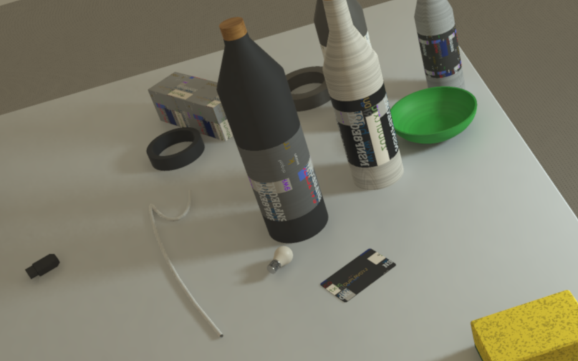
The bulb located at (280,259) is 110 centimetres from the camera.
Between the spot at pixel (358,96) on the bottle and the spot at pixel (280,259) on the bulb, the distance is 24.4 centimetres.
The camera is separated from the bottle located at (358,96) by 111.4 centimetres.
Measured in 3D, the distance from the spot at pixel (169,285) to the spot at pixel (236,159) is 30.2 centimetres.
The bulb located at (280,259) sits 110 centimetres from the camera.
